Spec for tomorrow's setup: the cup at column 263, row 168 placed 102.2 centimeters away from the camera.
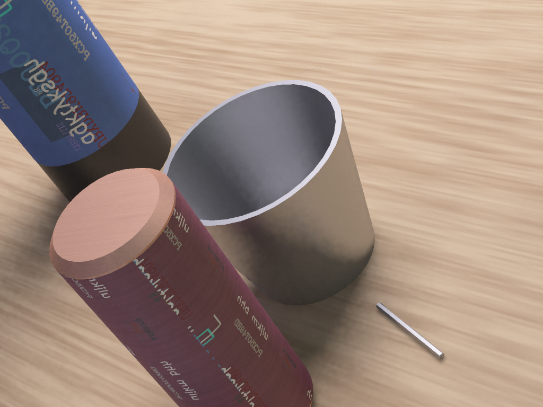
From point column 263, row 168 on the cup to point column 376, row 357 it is 11.9 centimeters.
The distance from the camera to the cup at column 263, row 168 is 50.9 centimeters.
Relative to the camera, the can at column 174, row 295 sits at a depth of 36.5 centimeters.
